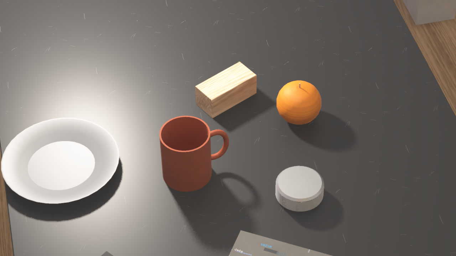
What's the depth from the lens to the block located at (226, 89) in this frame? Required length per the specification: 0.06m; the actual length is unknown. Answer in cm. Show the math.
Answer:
Physical size ≈ 12.3 cm
Edge pixels: (198, 105), (254, 73)
Size in the image = sqrt((254 - 198)^2 + (105 - 73)^2) = 64 px
Focal length ≈ 1110 px
Distance from the camera = focal length * physical size / size in the image = 1110 * 12.3 / 64 = 213.3 cm
